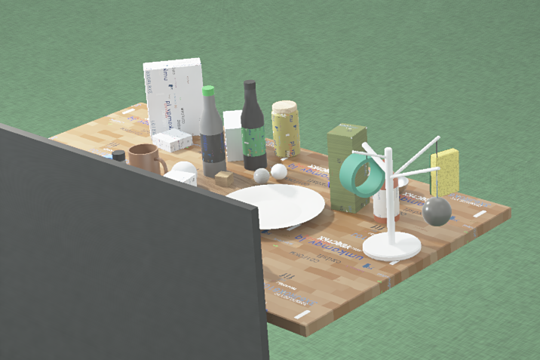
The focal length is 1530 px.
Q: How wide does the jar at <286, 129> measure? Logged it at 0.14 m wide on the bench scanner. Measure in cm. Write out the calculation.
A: Physical span ≈ 14.0 cm (given)
No estimate is needed, so the answer is 14.0 cm.
